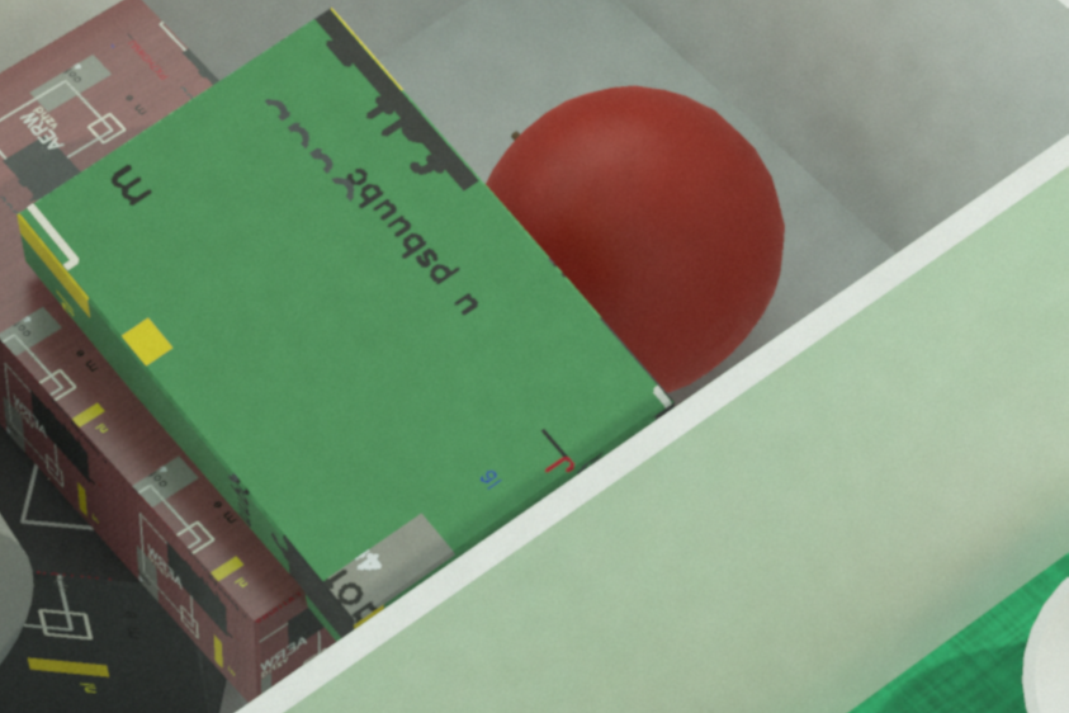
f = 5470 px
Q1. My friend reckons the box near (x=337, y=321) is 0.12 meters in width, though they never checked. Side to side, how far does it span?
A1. 0.1 meters

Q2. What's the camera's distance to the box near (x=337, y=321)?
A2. 1.34 meters

